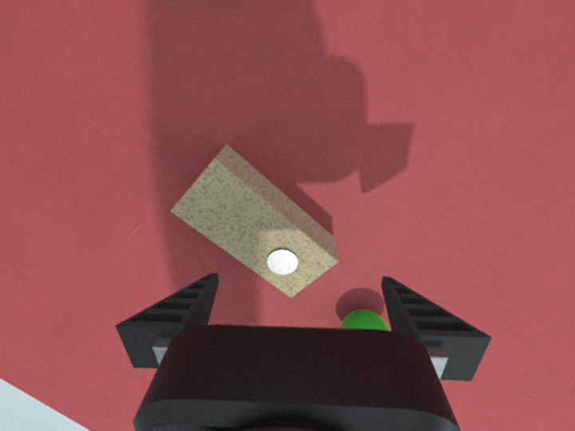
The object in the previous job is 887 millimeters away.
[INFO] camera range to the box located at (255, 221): 183 millimeters
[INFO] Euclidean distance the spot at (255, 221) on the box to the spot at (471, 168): 149 millimeters
